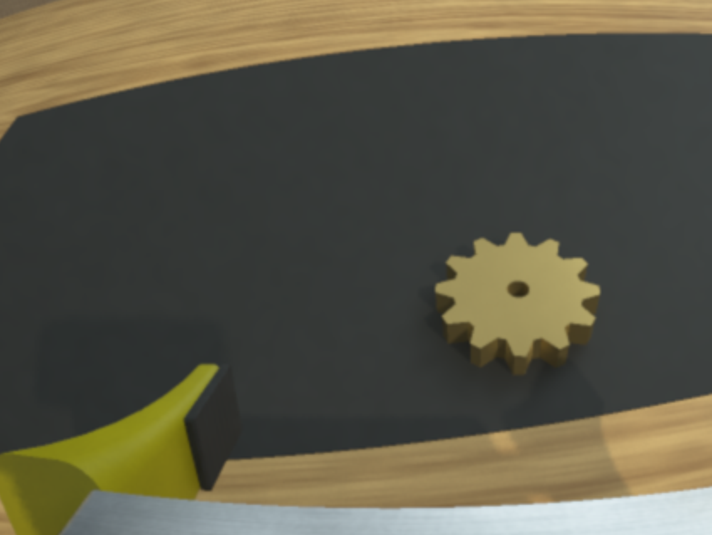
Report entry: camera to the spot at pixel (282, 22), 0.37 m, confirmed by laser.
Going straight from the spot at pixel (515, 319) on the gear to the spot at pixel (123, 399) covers 0.12 m.
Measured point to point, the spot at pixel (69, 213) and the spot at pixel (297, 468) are 0.17 m apart.
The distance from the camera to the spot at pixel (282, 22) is 0.37 m.
